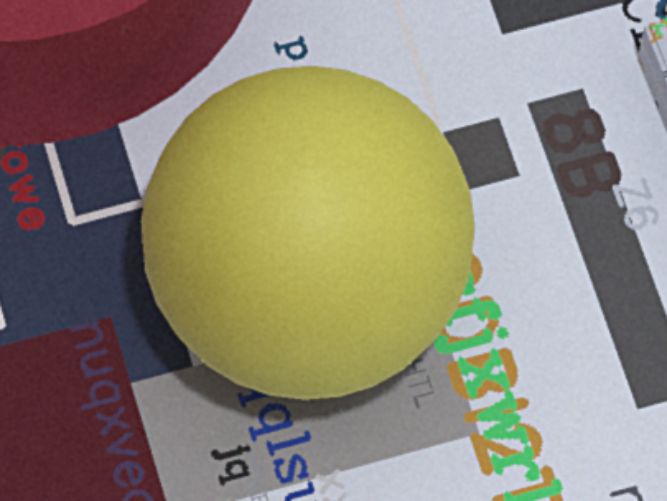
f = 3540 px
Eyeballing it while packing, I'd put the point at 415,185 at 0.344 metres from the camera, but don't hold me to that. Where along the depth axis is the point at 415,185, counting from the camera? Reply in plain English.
0.684 metres.

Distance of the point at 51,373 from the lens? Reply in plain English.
About 0.731 metres from the camera.

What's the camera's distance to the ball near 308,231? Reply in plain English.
Its depth is about 0.675 metres.

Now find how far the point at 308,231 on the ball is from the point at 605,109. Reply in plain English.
Straight line: 0.107 metres.

